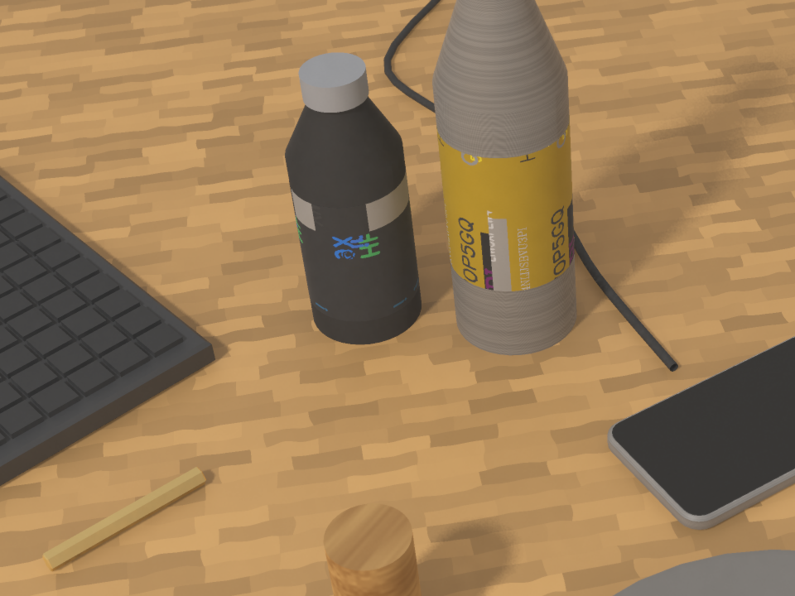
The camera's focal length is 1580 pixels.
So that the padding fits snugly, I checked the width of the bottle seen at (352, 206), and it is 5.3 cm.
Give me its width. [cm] 5.3
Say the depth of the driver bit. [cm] 67.7
